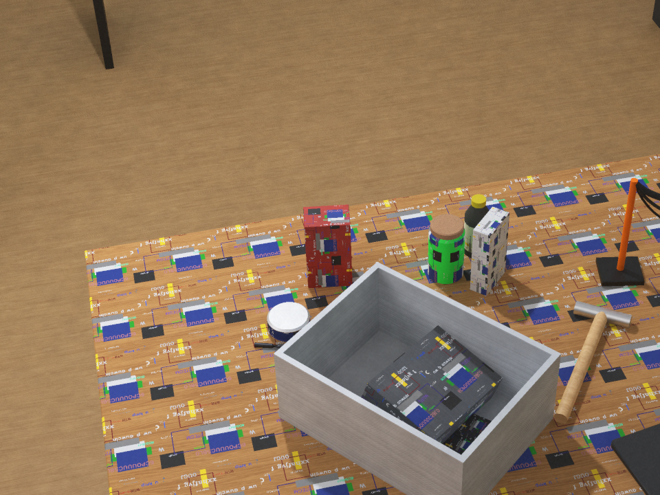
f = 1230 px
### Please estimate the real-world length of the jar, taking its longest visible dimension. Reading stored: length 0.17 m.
0.17 m

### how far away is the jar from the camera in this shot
2.87 m

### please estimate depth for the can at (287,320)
2.82 m

